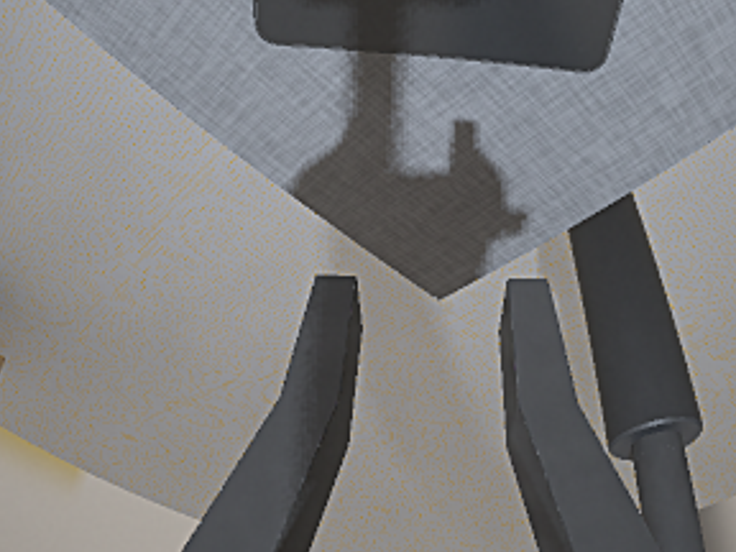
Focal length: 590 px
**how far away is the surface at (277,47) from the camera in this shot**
About 239 mm.

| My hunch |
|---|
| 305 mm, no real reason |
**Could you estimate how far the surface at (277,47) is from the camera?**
About 239 mm.

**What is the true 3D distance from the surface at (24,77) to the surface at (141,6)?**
About 1477 mm.

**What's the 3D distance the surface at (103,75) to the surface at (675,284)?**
About 1826 mm.

